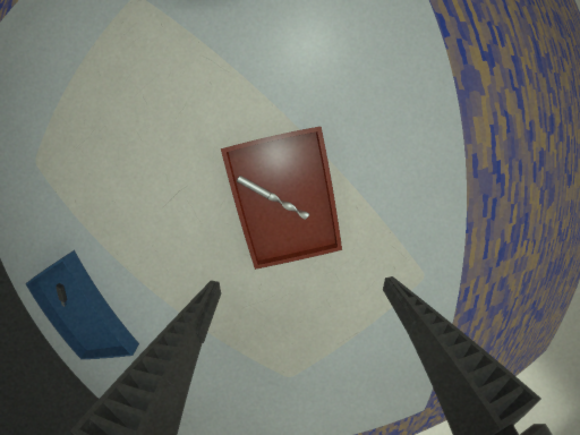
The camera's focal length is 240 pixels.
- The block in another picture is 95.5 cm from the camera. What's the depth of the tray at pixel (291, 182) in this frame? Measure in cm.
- The scene depth at the tray at pixel (291, 182) is 23.7 cm.
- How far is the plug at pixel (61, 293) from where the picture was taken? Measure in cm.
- The plug at pixel (61, 293) is at a depth of 25.4 cm.
